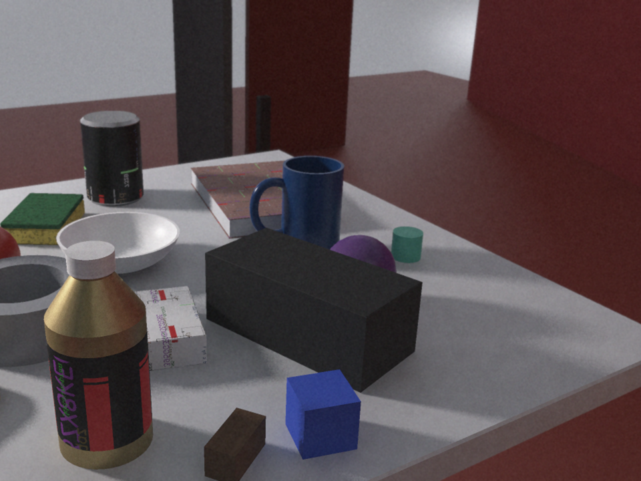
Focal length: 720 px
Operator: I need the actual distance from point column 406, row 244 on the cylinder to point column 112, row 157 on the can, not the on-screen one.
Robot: Roughly 38.4 cm.
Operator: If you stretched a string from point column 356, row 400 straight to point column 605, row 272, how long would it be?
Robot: The distance is about 249.7 cm.
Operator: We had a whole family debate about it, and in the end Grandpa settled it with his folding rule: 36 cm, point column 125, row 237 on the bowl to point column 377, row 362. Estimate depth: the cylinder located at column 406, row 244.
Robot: Depth: 78.1 cm.
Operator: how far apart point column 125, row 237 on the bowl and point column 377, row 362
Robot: Straight line: 36 cm.
